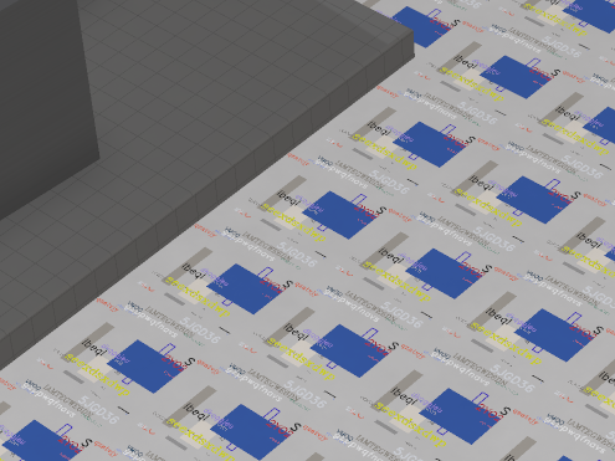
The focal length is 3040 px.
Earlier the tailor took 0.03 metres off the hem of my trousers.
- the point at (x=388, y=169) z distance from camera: 3.4 metres
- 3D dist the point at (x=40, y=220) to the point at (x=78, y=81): 0.1 metres
